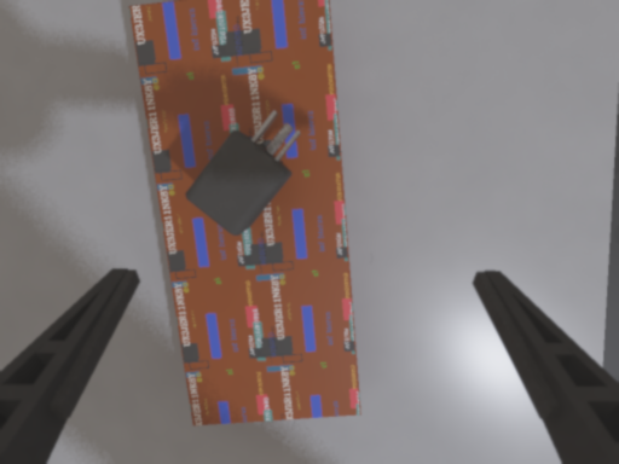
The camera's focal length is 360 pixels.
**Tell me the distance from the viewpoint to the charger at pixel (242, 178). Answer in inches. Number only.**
5.8

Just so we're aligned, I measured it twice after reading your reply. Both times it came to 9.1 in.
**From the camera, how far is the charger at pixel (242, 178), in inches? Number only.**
9.1

